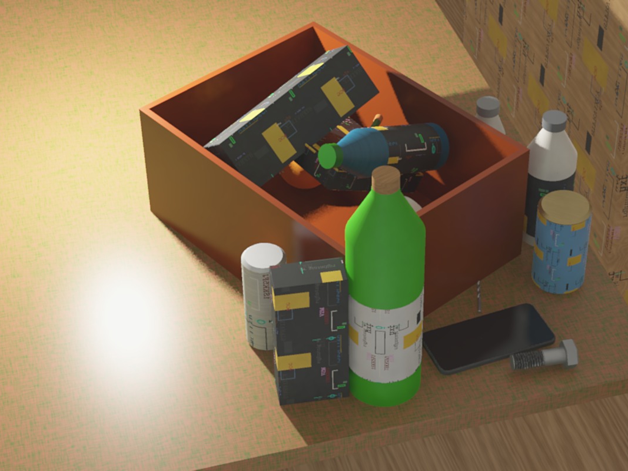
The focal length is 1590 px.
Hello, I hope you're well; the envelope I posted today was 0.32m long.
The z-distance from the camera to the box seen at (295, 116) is 1.99m.
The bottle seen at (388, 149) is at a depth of 1.95m.
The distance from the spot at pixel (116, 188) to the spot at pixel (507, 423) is 1.17m.
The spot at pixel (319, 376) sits 1.84m from the camera.
